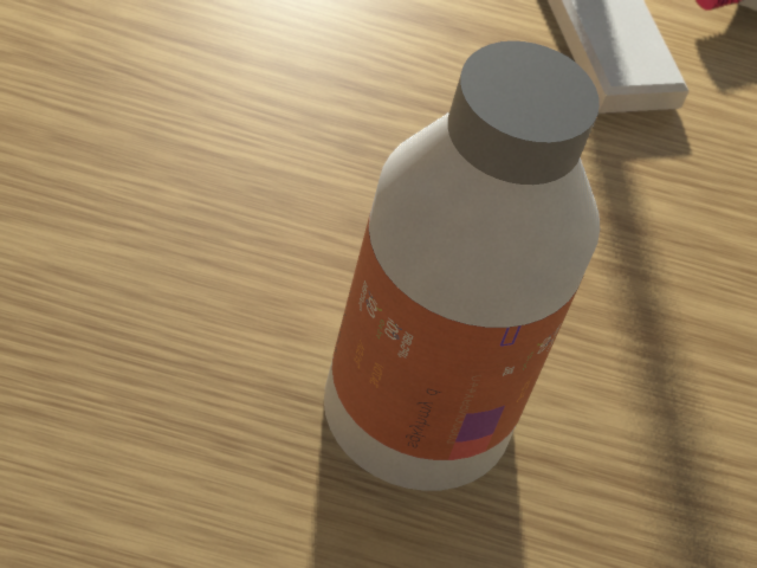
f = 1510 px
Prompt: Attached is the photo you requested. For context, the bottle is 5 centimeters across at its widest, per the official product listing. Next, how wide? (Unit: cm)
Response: 5

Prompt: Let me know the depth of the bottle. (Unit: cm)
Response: 32.8

